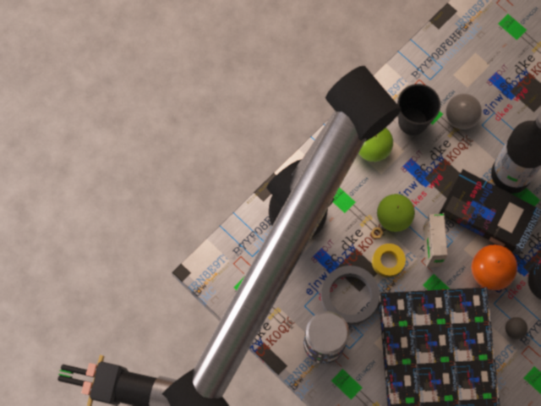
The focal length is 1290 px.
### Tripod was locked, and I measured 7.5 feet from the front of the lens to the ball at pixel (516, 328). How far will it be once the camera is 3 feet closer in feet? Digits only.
4.5

